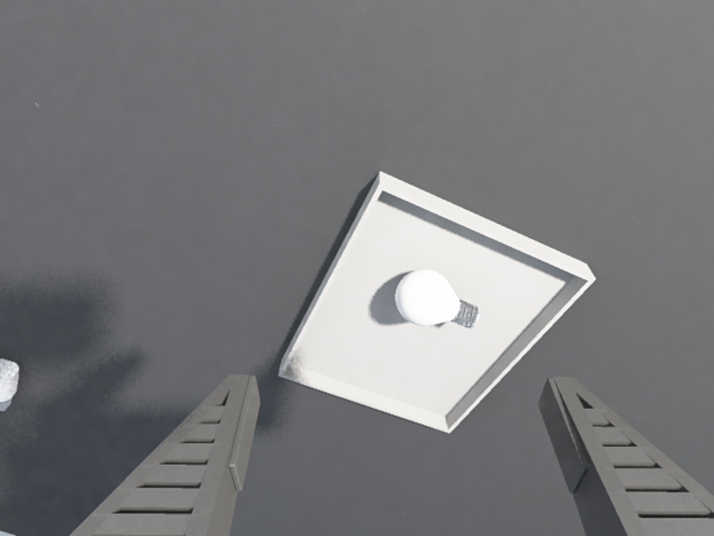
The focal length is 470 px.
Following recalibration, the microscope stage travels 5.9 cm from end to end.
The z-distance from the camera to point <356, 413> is 30.2 cm.
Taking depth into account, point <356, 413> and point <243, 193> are 16.2 cm apart.
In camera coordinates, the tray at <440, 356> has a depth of 26.6 cm.
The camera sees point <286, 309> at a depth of 25.5 cm.
